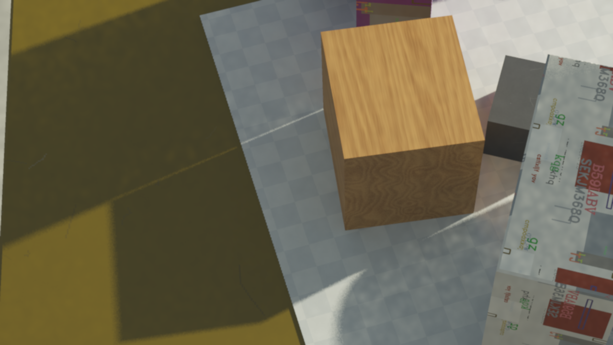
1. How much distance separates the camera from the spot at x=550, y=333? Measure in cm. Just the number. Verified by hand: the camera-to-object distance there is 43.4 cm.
43.4
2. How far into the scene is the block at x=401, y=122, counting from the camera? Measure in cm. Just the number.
57.4
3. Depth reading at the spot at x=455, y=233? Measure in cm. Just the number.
61.4
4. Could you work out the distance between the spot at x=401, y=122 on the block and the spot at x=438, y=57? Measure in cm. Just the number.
4.1
